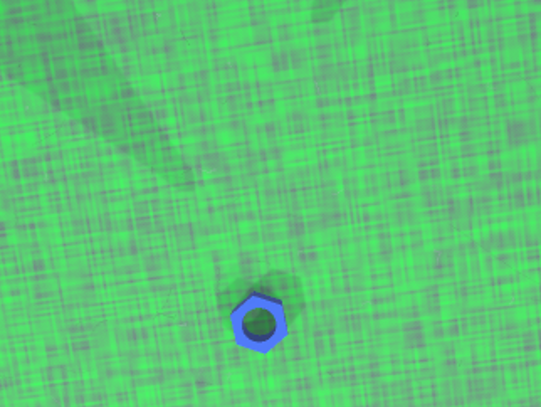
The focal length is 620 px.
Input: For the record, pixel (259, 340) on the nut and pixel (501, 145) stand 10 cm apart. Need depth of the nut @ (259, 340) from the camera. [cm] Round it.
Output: about 20 cm
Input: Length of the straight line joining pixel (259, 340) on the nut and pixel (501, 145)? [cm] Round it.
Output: 10 cm
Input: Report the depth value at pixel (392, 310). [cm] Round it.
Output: about 21 cm
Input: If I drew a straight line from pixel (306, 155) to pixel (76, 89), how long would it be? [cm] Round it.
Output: about 8 cm
